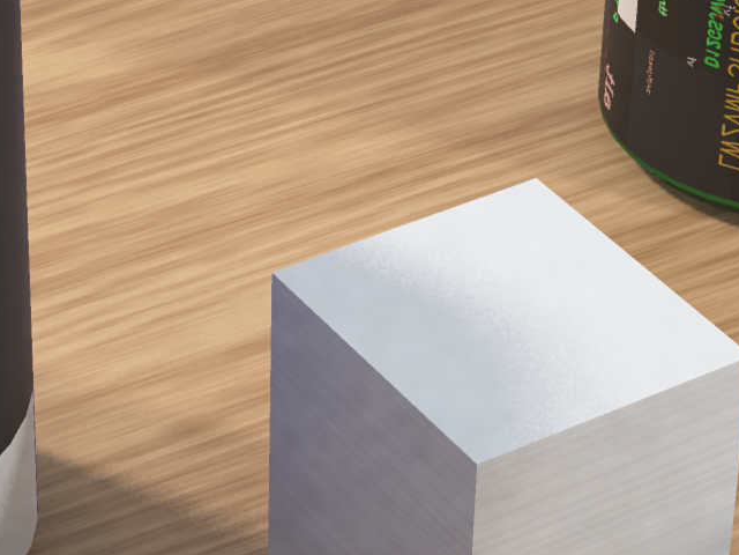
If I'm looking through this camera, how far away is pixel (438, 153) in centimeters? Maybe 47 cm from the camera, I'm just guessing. approximately 60.3cm
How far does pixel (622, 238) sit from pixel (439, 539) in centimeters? approximately 13.7cm
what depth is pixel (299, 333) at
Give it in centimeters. approximately 47.3cm
